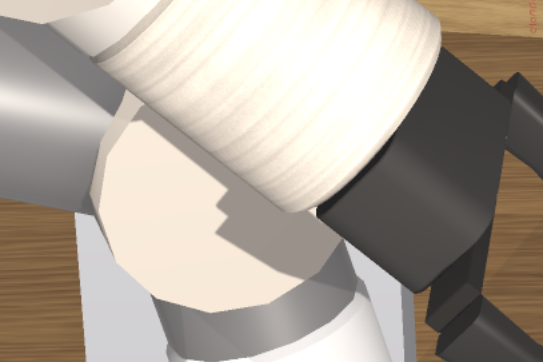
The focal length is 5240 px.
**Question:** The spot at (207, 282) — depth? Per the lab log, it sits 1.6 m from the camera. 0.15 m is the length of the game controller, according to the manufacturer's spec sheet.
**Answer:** 1.6 m

